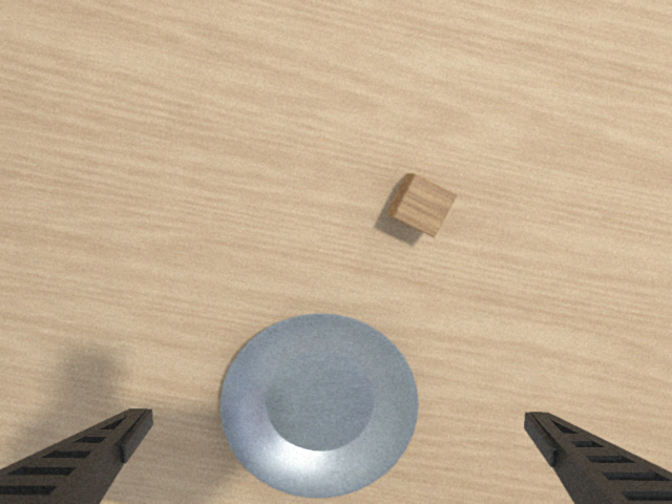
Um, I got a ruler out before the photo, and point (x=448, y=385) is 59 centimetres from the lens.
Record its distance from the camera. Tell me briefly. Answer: Point (x=448, y=385) sits 59 centimetres from the camera.
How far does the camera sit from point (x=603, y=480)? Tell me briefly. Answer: The camera is separated from point (x=603, y=480) by 14.4 centimetres.
